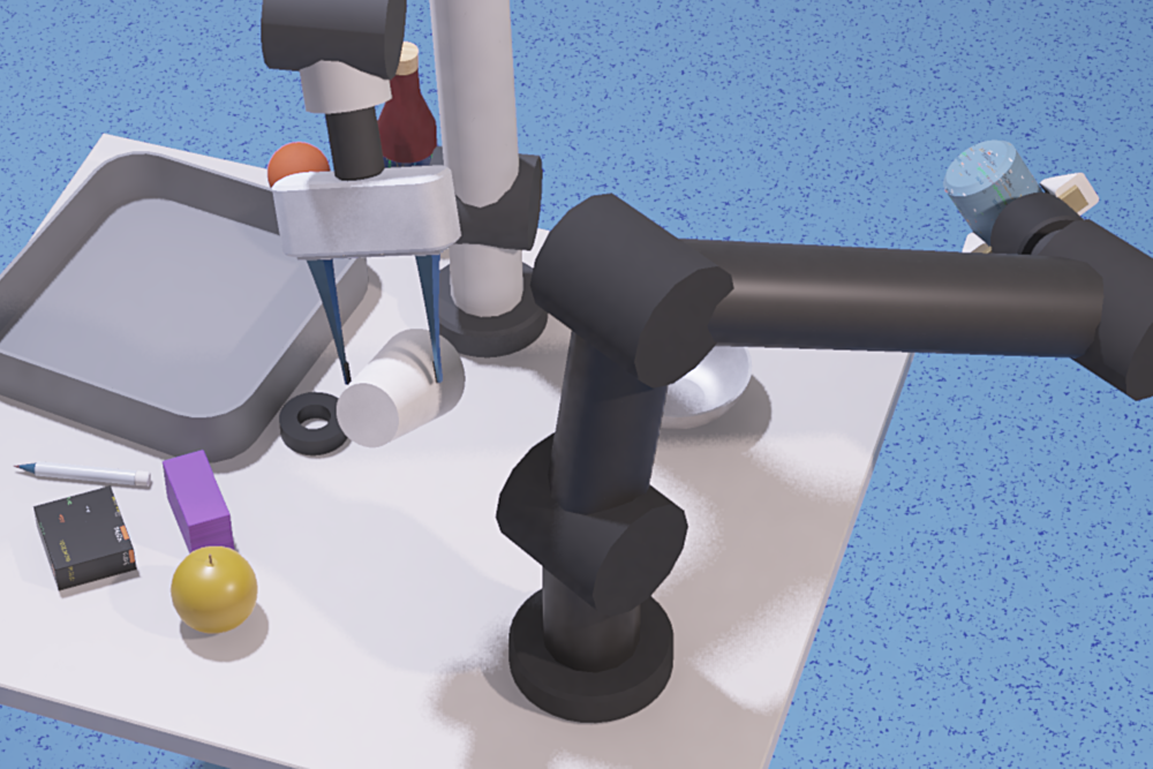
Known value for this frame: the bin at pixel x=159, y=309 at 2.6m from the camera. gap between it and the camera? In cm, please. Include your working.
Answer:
Distance from the camera = 260.0 cm (given)
So the depth is 260.0 cm.
